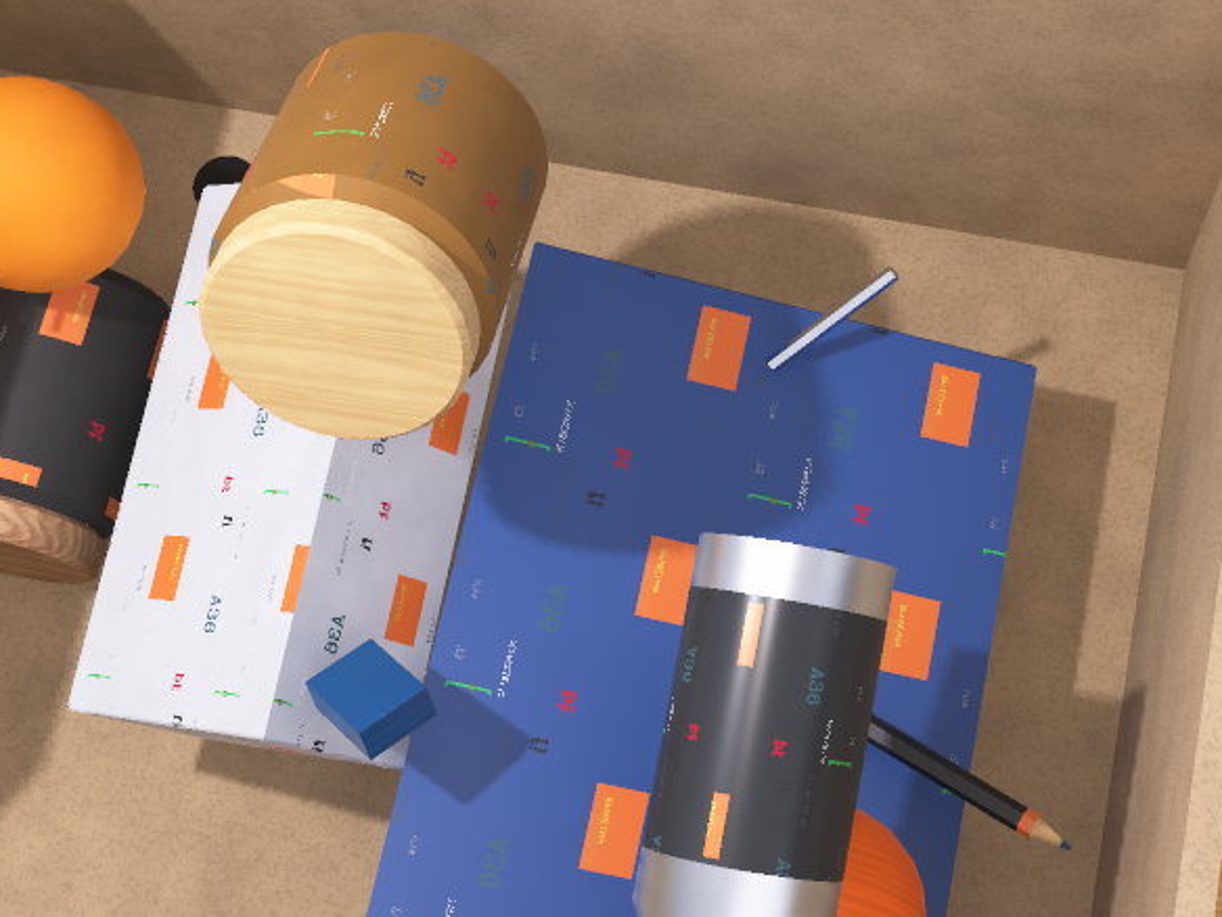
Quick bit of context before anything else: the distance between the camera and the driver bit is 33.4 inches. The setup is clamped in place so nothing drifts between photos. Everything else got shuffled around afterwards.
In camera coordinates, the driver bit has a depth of 33.4 inches.
